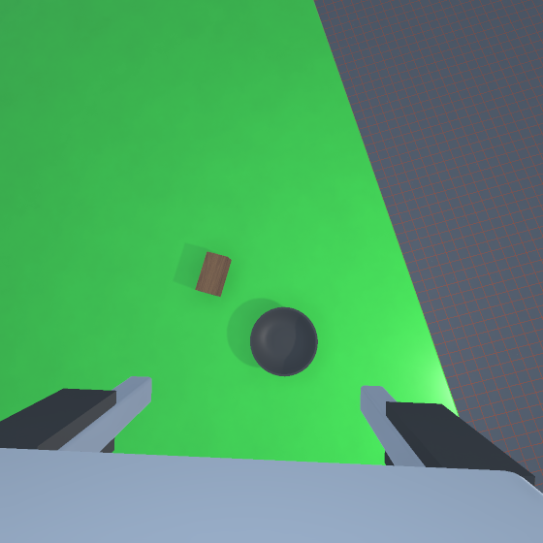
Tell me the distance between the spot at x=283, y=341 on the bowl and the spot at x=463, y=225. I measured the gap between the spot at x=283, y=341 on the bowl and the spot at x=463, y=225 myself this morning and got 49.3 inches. 49.3 inches
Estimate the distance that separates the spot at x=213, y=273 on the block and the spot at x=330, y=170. around 10 inches
